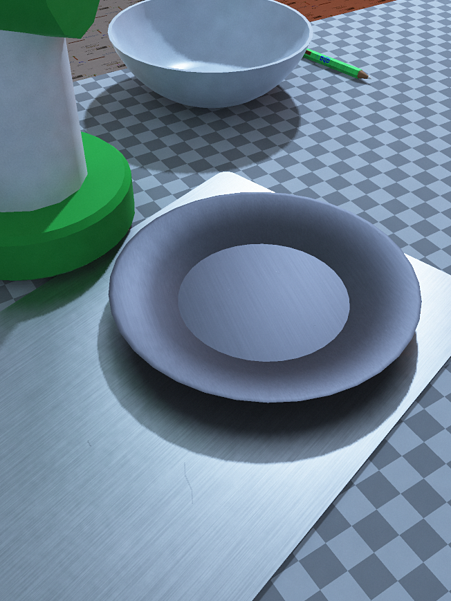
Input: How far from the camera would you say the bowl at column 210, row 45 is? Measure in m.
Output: 0.667
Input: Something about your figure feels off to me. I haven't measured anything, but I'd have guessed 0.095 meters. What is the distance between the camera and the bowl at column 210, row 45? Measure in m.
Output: 0.667
